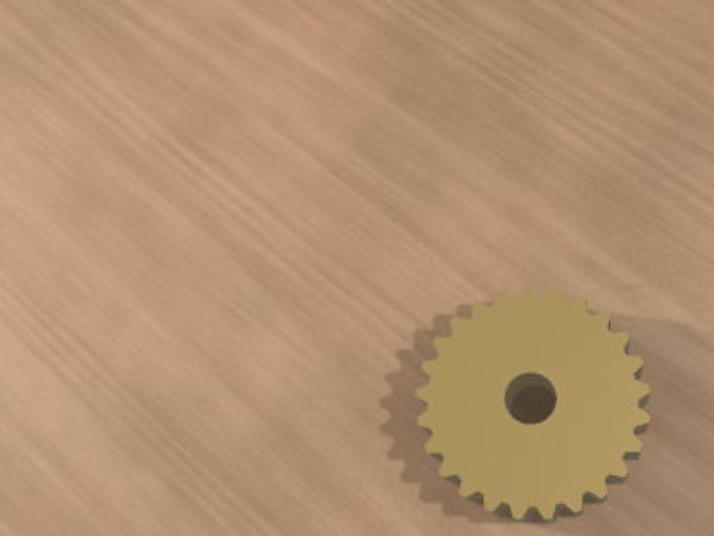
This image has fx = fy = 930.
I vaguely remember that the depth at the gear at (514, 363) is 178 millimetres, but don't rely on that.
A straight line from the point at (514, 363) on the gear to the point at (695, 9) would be 103 millimetres long.
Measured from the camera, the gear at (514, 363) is 194 millimetres away.
